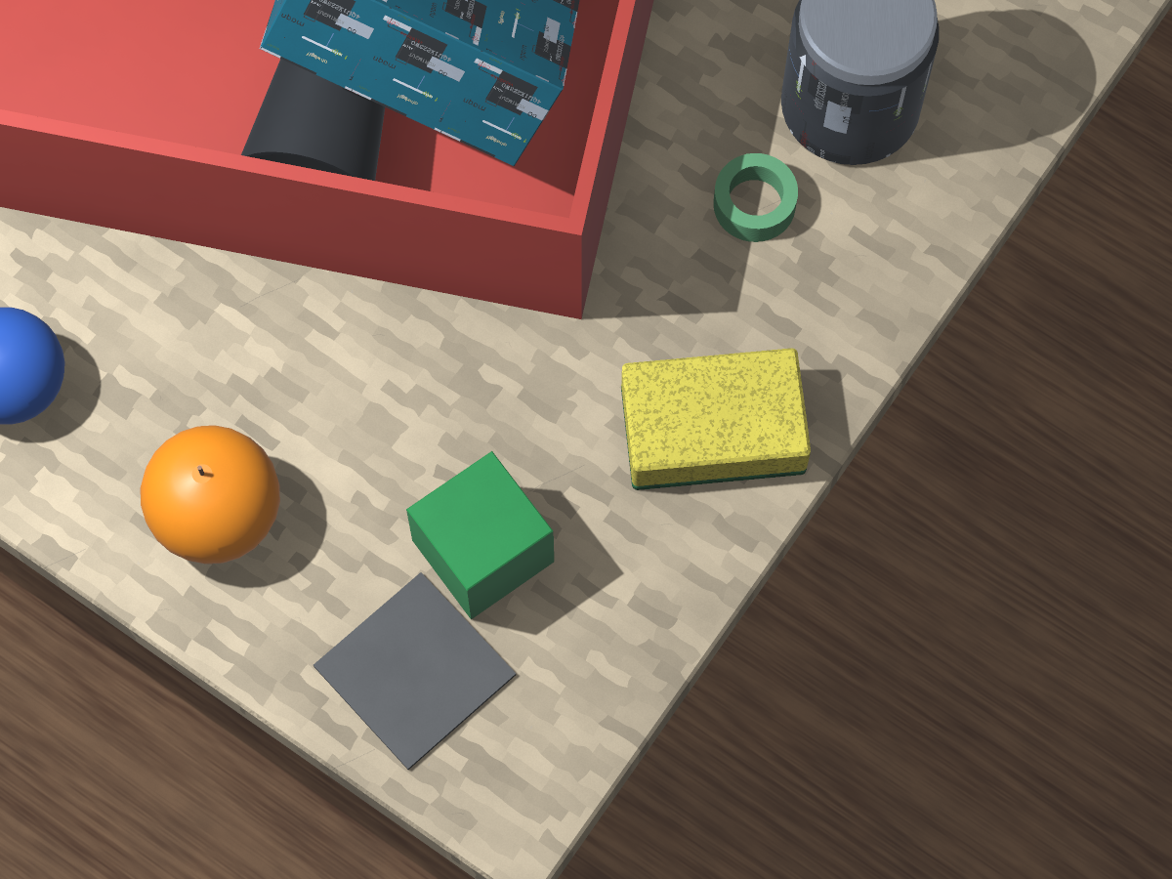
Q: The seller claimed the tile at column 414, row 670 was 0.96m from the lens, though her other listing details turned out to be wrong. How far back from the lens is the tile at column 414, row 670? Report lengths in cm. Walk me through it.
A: Physical span ≈ 8.0 cm
Opposite edges: (360, 717), (468, 622)
Apparent span = √((468 - 360)² + (717 - 622)²) = 144 px
Focal length ≈ 2750 px
Distance from the camera = focal length × physical span / apparent span = 2750 × 8.0 / 144 = 152.8 cm
